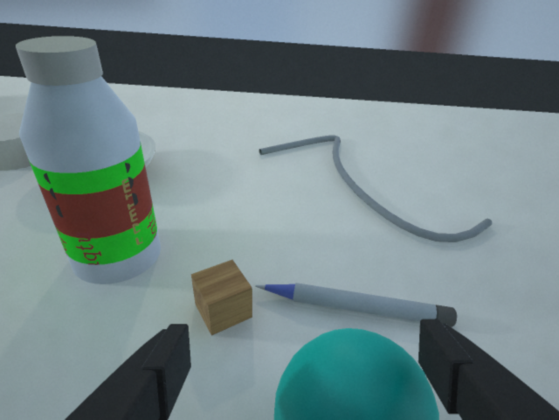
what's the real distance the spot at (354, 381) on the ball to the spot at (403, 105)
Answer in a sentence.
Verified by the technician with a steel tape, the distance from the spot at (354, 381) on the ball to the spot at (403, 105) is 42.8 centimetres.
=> Measured in 3D, the distance from the spot at (354, 381) on the ball to the spot at (403, 105) is 42.8 centimetres.
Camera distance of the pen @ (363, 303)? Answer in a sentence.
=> Seen from the camera, the pen @ (363, 303) lies at a depth of 19.7 centimetres.
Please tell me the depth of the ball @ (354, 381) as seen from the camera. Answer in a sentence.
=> Seen from the camera, the ball @ (354, 381) lies at a depth of 11.2 centimetres.
